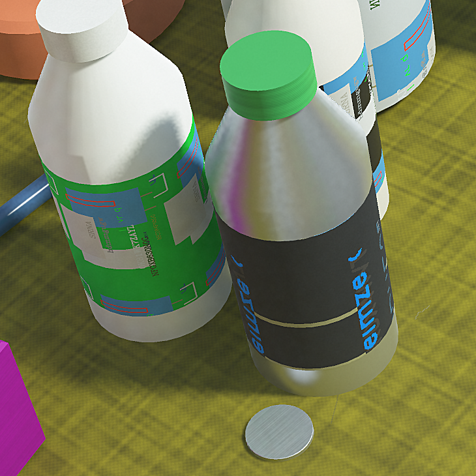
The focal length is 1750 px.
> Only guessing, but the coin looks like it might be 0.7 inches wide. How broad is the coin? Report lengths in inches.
1 inch
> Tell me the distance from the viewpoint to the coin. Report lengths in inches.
24.7 inches
